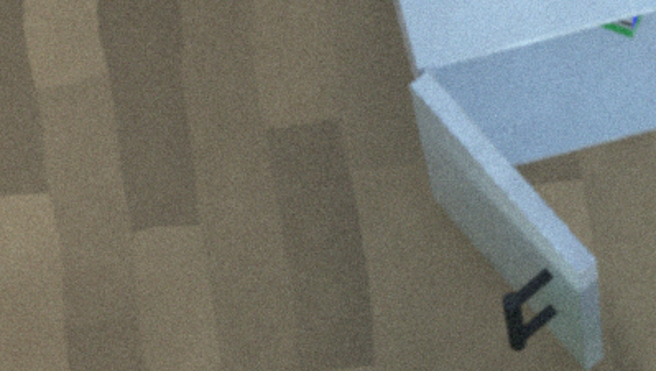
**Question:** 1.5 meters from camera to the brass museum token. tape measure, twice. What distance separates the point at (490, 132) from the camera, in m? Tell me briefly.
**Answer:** The camera sees the point at (490, 132) at a depth of 2.9 meters.

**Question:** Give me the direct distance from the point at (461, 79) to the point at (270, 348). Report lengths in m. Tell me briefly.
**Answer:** The point at (461, 79) and the point at (270, 348) are 0.22 meters apart.

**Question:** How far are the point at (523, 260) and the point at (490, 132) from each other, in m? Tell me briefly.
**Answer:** From the point at (523, 260) to the point at (490, 132) it is 0.18 meters.

